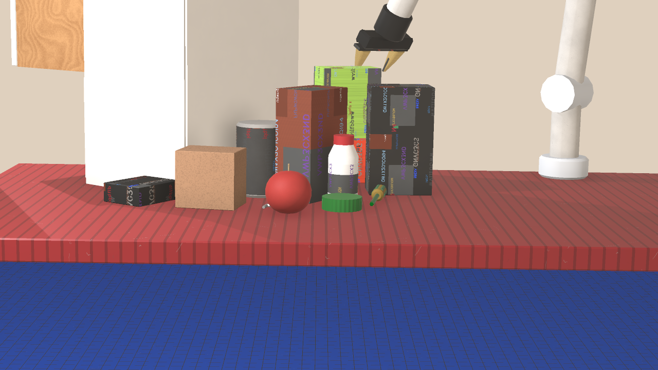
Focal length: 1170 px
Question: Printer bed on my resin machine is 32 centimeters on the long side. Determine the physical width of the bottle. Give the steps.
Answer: Distance ≈ 169.7 cm
Endpoints: (328, 163), (358, 164)
Size in the image = √((358 − 328)² + (164 − 163)²) = 30 px
True size = distance × size in the image / focal length = 169.7 × 30 / 1170 = 4.4 cm
